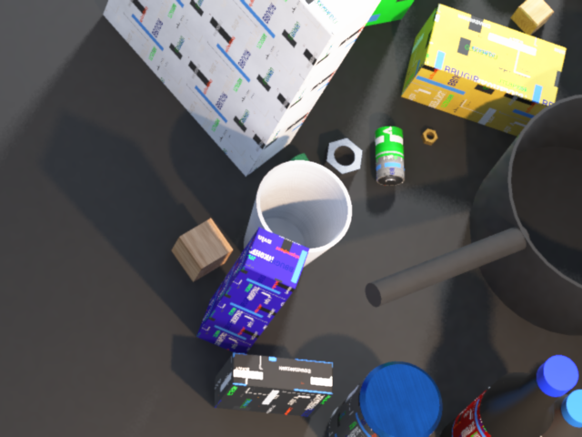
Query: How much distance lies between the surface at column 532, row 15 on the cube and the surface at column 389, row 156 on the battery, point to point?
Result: Roughly 0.22 meters.
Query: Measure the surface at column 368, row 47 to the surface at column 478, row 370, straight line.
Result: Approximately 0.33 meters.
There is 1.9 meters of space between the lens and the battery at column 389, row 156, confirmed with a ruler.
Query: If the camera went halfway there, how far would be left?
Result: That comes to 0.95 meters.
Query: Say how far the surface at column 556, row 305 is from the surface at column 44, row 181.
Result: It comes to 0.44 meters.
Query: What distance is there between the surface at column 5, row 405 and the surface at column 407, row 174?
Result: I get 0.41 meters.
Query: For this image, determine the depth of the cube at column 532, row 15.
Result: 1.99 meters.
